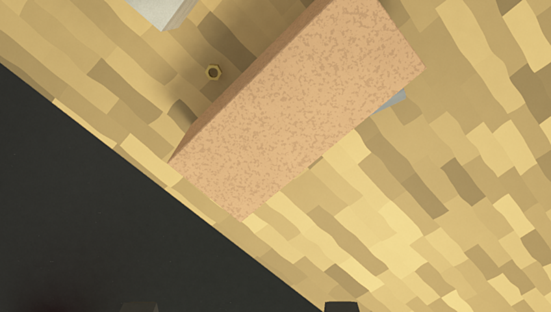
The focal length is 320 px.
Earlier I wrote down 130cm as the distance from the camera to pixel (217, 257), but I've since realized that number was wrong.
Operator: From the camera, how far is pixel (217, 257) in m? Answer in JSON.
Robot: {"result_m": 1.206}
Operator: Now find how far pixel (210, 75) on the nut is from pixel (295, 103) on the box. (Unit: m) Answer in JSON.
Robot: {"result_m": 0.107}
